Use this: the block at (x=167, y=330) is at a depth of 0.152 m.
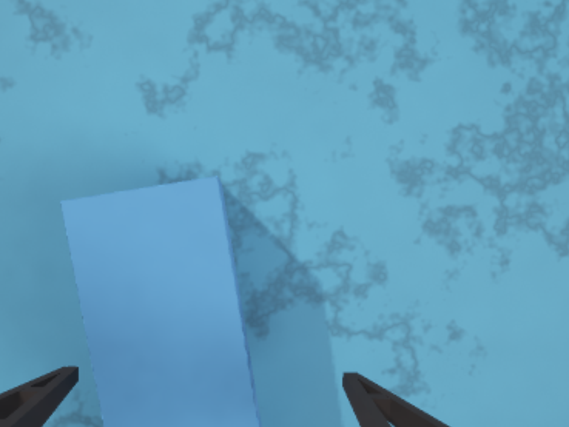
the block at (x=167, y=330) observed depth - 0.152 m
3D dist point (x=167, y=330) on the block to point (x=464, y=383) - 0.177 m
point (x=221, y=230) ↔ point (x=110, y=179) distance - 0.098 m
